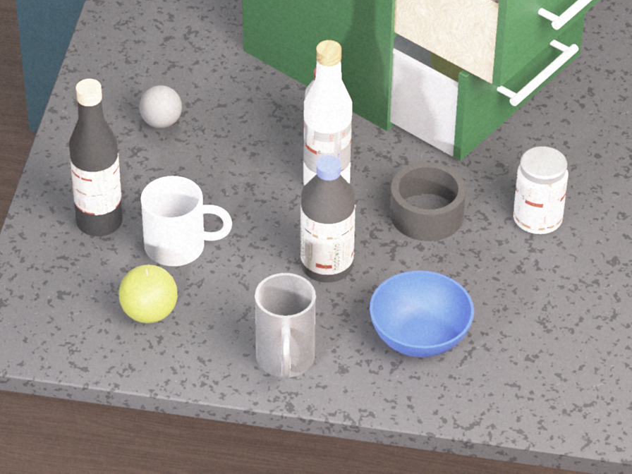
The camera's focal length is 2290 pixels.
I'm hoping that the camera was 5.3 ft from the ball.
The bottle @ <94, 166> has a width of 0.2 ft.
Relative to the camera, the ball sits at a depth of 9.9 ft.
